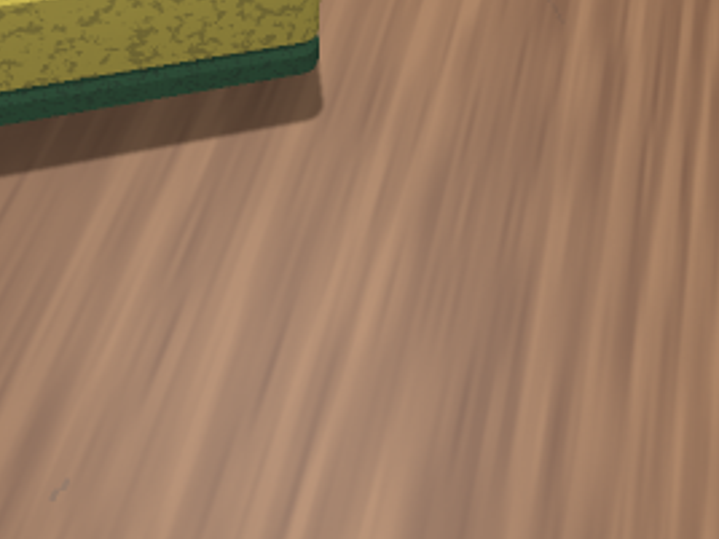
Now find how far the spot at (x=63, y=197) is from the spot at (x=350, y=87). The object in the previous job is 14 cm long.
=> around 4.5 cm
